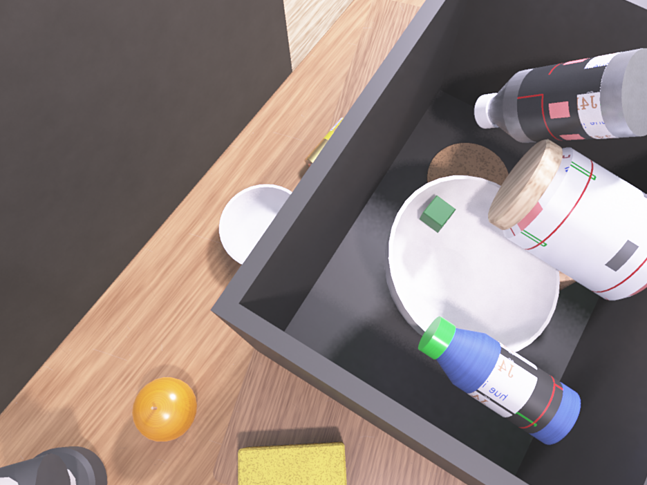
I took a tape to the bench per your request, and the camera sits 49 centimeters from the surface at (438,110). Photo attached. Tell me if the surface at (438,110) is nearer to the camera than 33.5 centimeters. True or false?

False.

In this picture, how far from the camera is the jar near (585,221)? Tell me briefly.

The scene depth at the jar near (585,221) is 29.3 centimeters.

